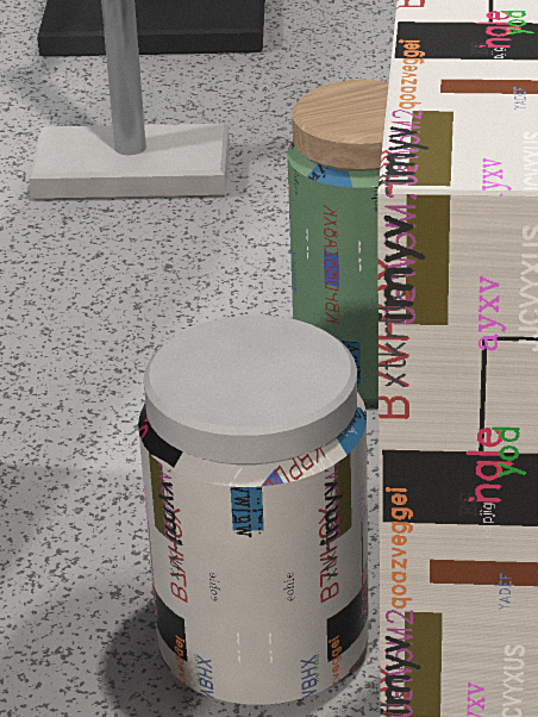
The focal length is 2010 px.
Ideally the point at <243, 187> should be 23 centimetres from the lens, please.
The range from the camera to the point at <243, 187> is 102.4 centimetres.
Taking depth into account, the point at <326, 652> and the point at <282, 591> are 3.7 centimetres apart.
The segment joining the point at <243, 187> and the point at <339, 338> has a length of 20.7 centimetres.
